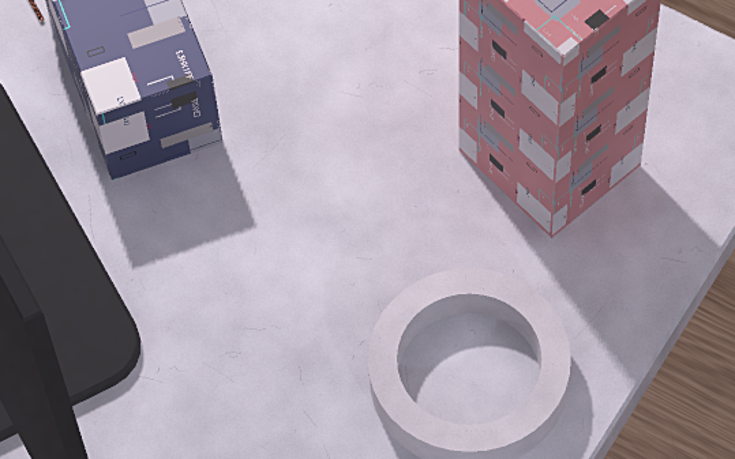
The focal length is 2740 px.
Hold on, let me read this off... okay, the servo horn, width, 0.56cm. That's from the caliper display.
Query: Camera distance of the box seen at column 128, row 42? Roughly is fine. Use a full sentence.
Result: In camera coordinates, the box seen at column 128, row 42 has a depth of 148cm.
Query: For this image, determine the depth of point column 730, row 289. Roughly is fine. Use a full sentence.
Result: The camera depth at point column 730, row 289 is 229cm.
